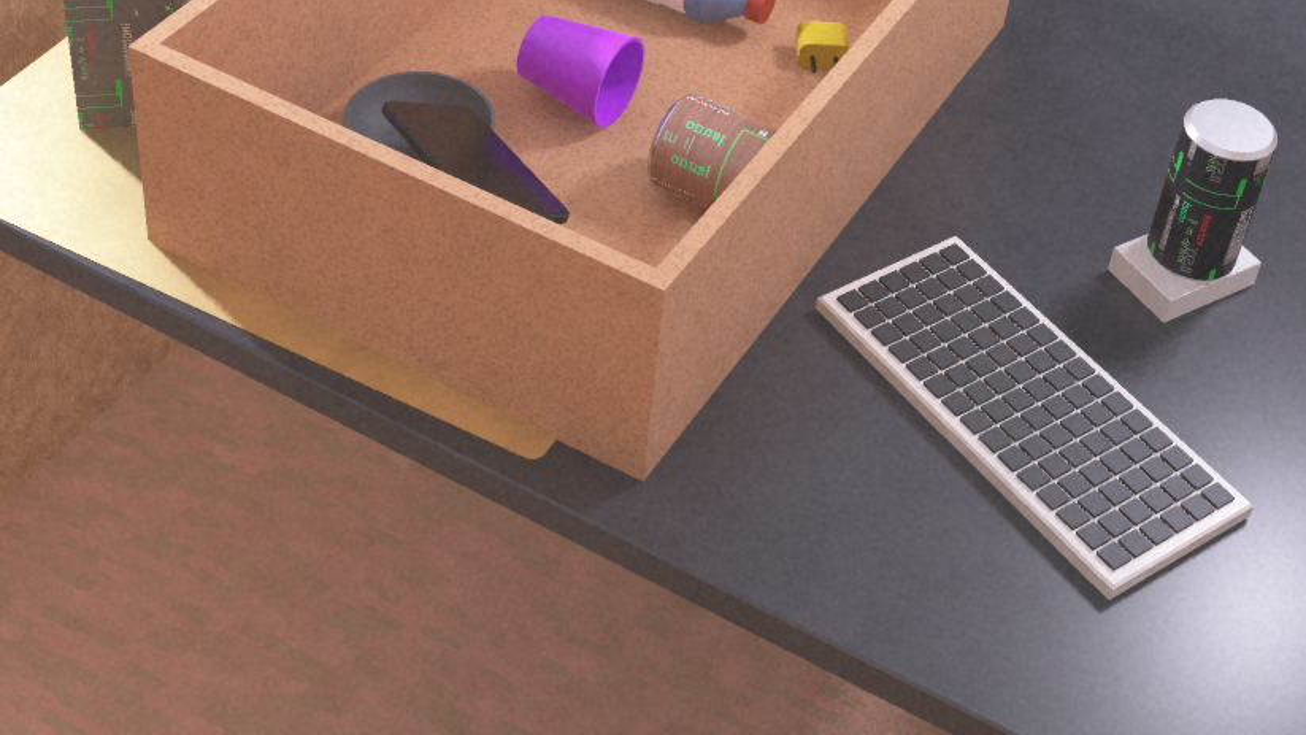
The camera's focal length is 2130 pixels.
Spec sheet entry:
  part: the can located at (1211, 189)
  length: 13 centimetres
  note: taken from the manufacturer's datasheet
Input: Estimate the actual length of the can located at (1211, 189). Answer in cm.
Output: 13
